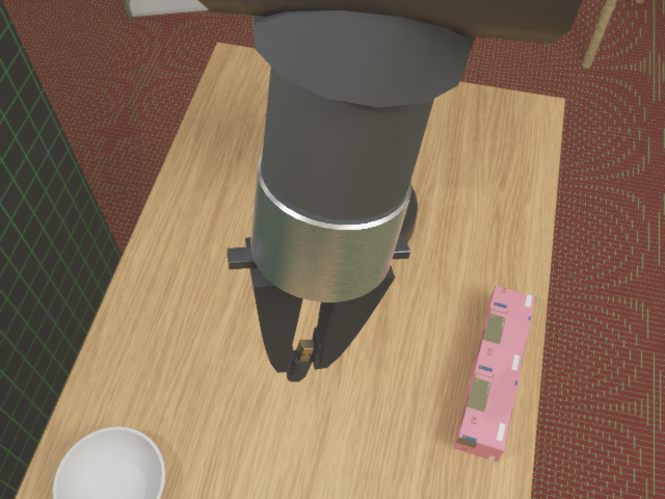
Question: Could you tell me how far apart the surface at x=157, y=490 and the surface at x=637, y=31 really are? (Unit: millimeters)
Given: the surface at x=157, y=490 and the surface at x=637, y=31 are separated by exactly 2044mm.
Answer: 2044mm

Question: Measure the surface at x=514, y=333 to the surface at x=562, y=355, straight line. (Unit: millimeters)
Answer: ~1001mm

